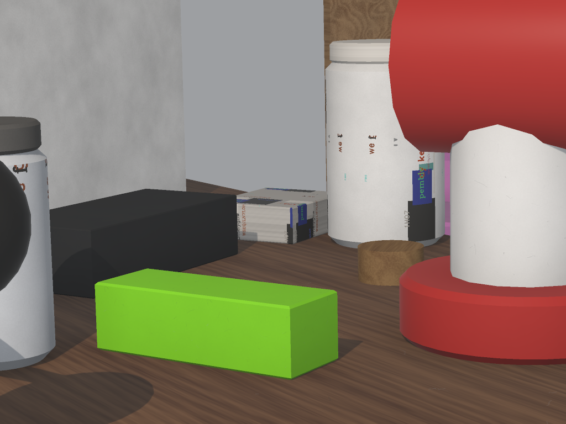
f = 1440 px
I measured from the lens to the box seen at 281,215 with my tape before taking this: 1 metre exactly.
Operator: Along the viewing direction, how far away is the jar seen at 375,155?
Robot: 0.96 metres
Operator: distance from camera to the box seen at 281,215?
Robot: 1 metre
